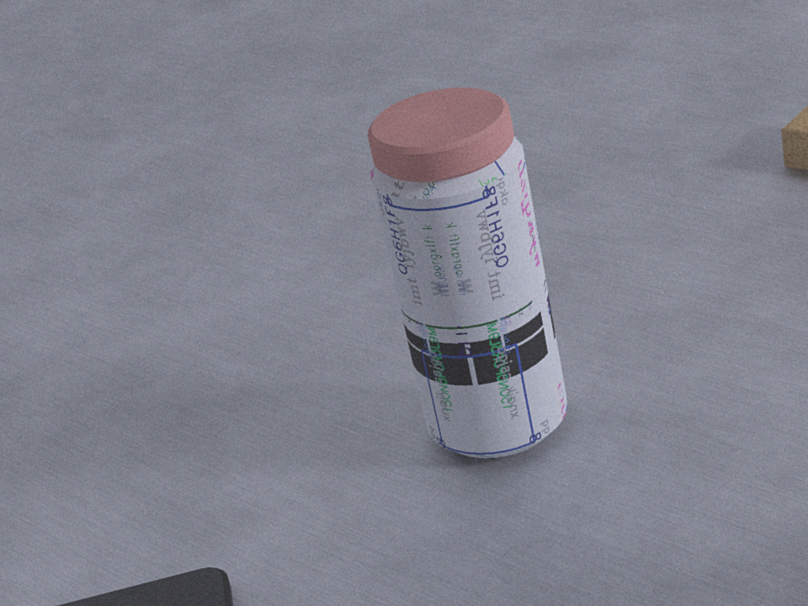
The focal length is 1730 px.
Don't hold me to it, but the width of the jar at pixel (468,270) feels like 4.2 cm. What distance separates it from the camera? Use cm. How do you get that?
Physical span ≈ 6.0 cm
Edges: (396, 289), (541, 257)
Apparent span = √((541 - 396)² + (289 - 257)²) = 148 px
Depth = focal length × physical span / apparent span = 1730 × 6.0 / 148 = 70.1 cm
